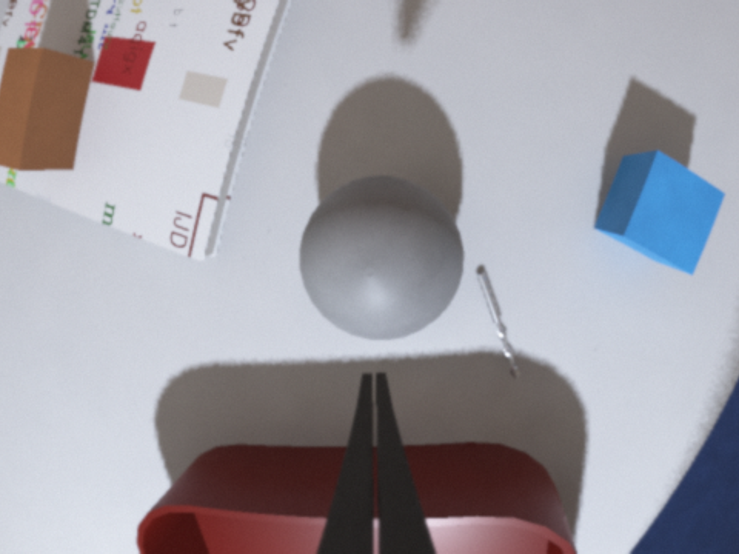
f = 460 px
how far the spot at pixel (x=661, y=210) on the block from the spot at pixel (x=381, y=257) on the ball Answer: 11.7 centimetres
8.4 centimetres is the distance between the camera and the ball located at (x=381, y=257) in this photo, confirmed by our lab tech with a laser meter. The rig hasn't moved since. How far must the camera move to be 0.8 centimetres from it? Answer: It works out to 7.6 centimetres.
